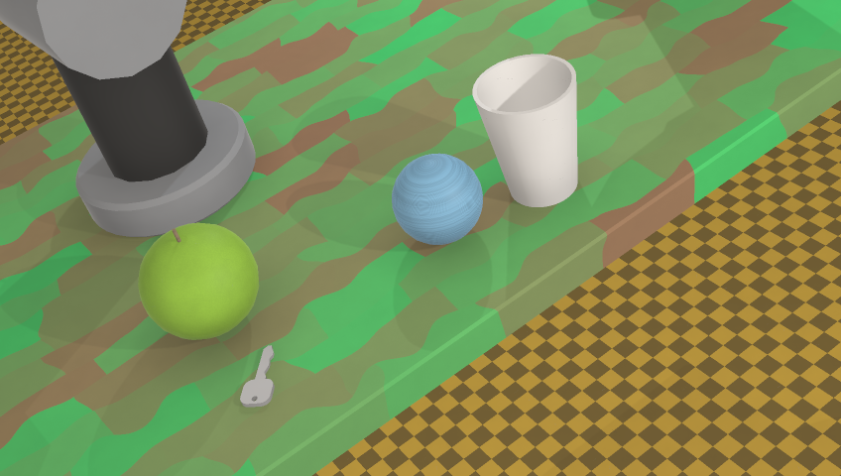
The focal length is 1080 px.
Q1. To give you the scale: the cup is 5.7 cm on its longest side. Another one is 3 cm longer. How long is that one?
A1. 8.7 cm

